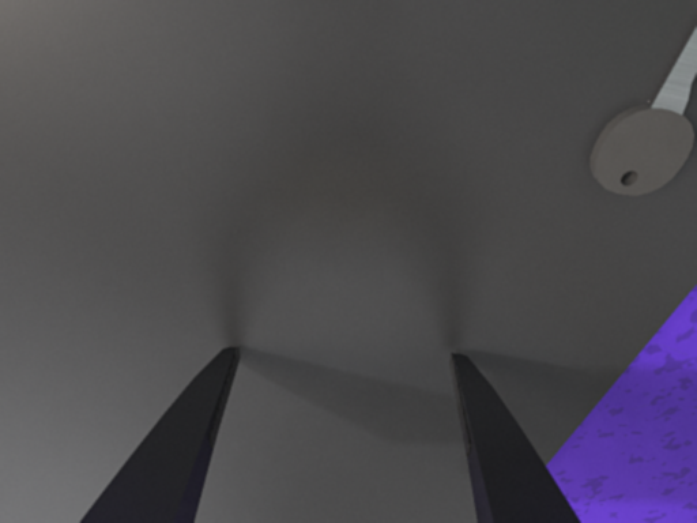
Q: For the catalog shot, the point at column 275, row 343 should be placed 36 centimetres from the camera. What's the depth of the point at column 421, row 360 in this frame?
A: Estimated at 16.2 centimetres.
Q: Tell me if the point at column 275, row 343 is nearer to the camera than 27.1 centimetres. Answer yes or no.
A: yes
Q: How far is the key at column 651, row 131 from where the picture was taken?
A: 11.5 centimetres or so.
